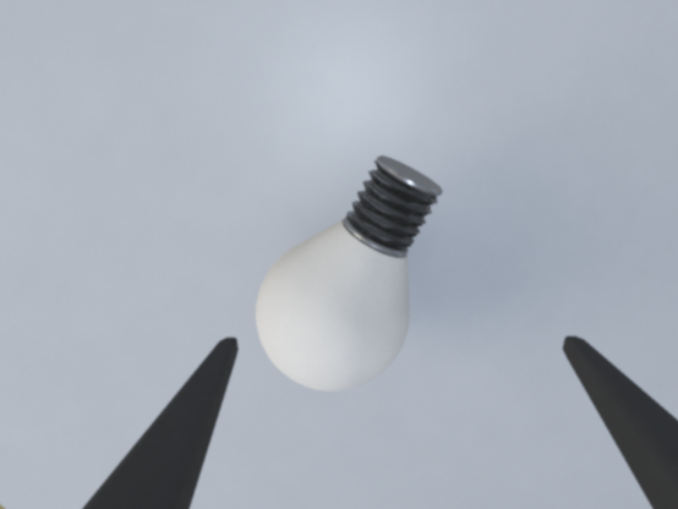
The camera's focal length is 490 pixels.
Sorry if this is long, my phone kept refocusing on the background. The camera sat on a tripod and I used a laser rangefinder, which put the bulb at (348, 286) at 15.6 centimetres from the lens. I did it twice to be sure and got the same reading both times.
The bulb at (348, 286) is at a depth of 15.6 centimetres.
